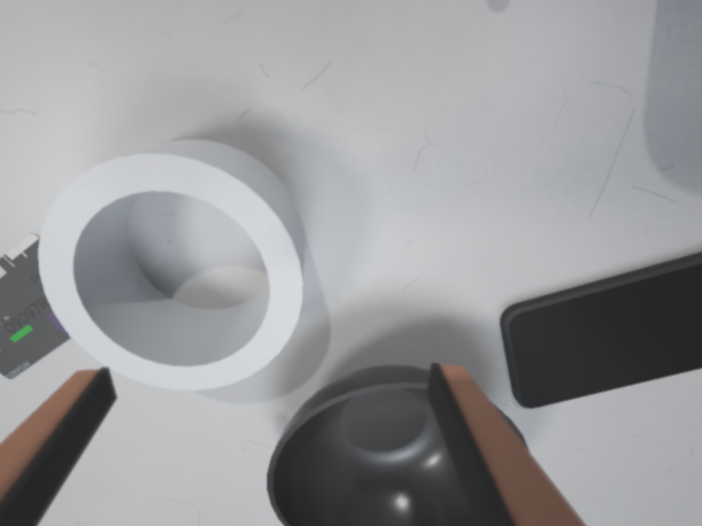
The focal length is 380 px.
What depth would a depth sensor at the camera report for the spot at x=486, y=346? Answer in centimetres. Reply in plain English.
That's 22.6 cm.
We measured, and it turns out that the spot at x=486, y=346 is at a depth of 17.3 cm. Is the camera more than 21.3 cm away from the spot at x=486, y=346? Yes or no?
no
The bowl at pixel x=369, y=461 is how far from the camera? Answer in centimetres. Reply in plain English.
Depth: 19 cm.
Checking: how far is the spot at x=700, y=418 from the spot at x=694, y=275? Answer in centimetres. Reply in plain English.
Straight line: 8.6 cm.
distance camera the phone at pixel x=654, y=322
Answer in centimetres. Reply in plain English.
The depth is 16.7 cm.
